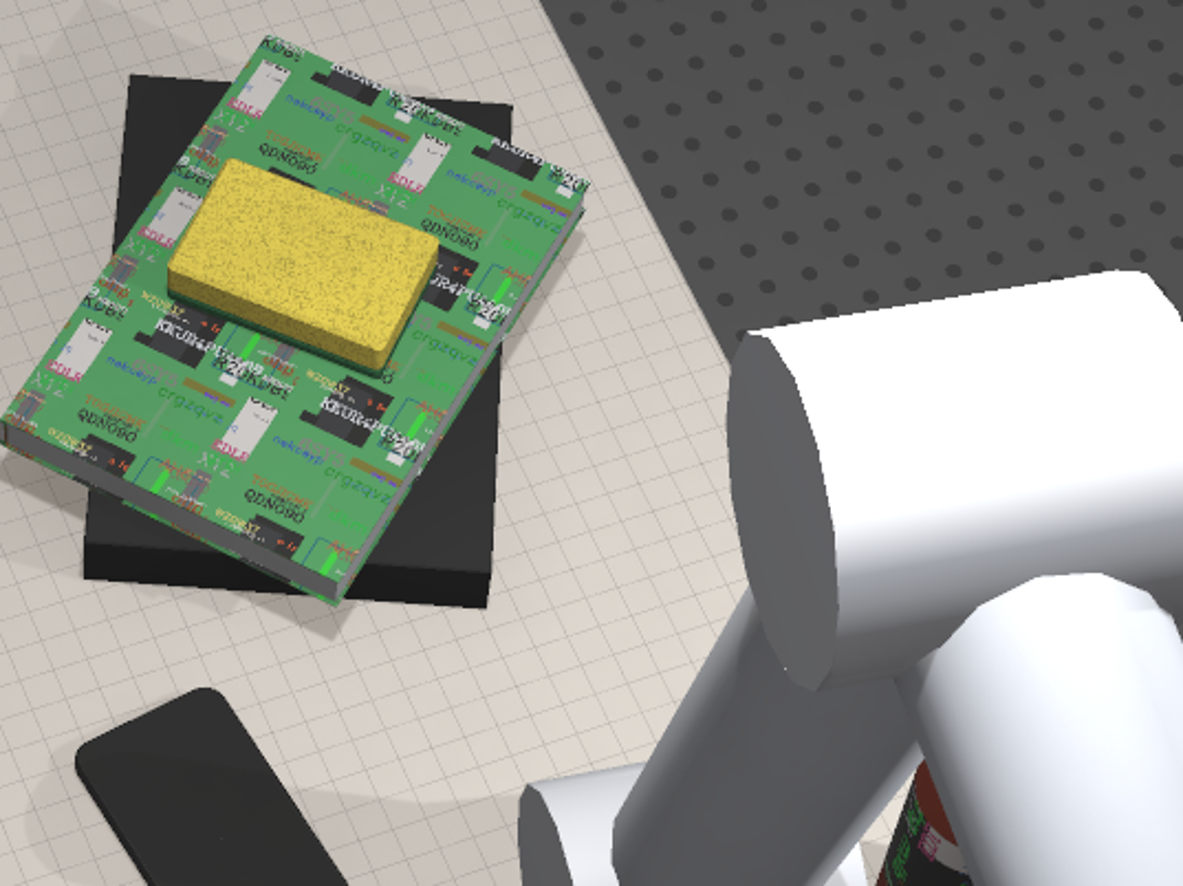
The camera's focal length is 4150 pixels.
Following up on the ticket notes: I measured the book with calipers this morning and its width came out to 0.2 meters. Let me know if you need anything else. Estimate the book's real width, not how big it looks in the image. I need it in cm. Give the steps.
Real size ≈ 20.0 cm (your figure)
No estimate is needed, so the answer is 20.0 cm.
